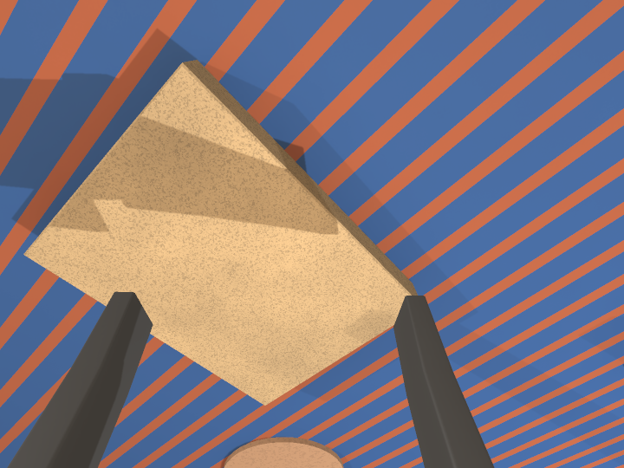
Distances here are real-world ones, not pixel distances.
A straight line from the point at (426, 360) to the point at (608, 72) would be 148 mm long.
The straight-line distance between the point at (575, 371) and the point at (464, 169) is 183 mm.
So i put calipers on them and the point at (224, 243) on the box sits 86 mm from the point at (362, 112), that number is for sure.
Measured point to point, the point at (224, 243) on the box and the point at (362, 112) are 86 mm apart.
